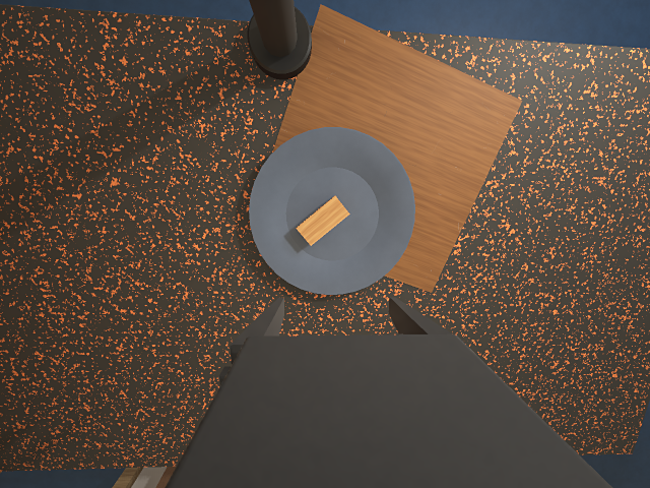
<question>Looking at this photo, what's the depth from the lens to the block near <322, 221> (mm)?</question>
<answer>387</answer>
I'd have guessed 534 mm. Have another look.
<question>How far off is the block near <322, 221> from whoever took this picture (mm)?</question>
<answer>387</answer>
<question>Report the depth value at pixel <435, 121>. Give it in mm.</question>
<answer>389</answer>
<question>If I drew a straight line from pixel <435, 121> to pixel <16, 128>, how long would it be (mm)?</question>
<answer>639</answer>
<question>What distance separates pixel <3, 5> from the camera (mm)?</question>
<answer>335</answer>
